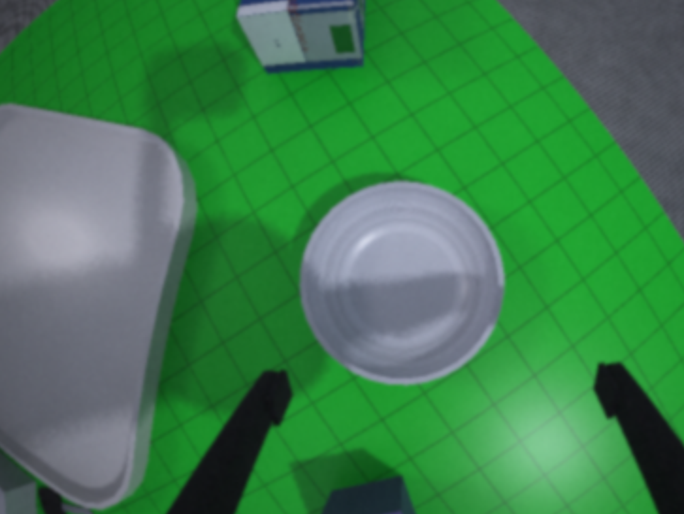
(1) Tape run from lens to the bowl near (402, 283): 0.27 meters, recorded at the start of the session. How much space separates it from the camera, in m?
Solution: The camera is 0.27 meters from the bowl near (402, 283).
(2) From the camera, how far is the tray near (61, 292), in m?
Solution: The camera is 0.311 meters from the tray near (61, 292).
